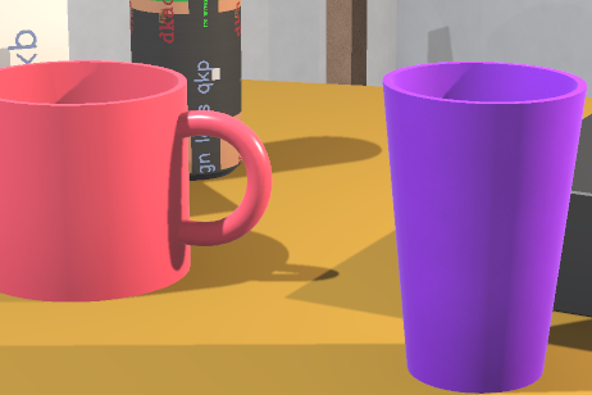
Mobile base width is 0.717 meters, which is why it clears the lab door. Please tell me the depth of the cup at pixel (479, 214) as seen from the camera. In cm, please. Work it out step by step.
Real span ≈ 11.6 cm
Edges: (485, 62), (485, 393)
Apparent span = 393 - 62 = 331 px
Focal length ≈ 1690 px
Depth = focal length × real span / apparent span = 1690 × 11.6 / 331 = 59.2 cm
